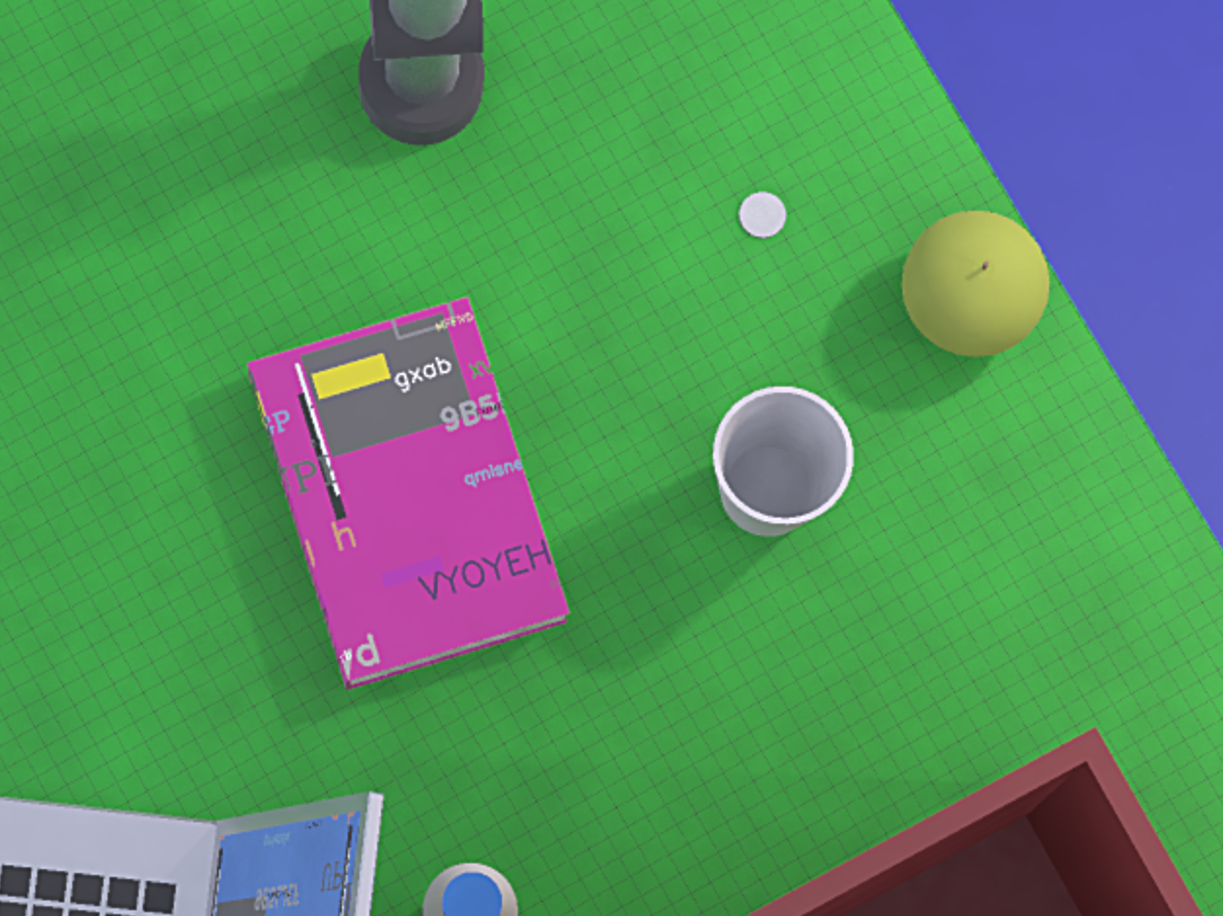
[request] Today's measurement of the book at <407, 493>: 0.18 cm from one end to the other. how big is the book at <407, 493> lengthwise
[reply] It looks closer to 0.18 meters, so I'd double-check that 0.18 cm.
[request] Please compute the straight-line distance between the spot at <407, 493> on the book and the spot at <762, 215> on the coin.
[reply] 0.25 meters
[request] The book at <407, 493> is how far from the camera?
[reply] 2.6 meters
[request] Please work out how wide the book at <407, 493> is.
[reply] 0.12 meters
